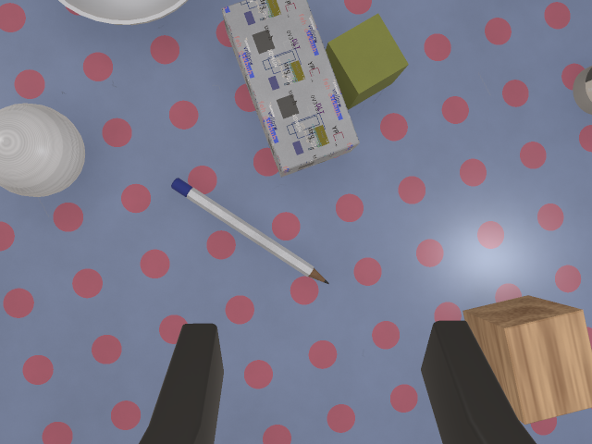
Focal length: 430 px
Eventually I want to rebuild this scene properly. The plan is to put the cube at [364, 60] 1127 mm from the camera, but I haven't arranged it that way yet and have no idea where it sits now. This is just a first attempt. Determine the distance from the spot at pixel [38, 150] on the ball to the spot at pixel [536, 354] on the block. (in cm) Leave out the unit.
36.7
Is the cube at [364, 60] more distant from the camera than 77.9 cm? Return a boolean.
false
